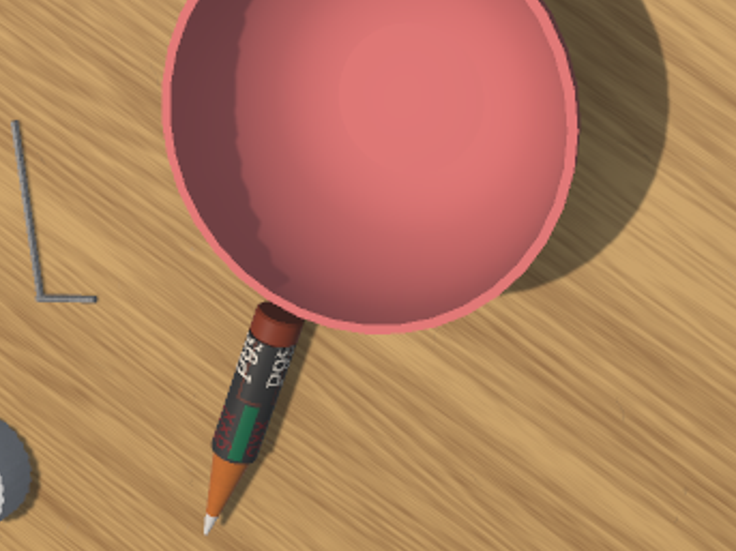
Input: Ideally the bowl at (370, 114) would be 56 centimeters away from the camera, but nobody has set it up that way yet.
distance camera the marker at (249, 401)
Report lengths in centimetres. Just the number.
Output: 45.9
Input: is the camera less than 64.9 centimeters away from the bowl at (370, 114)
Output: Yes.
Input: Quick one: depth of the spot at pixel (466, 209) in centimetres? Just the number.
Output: 41.9
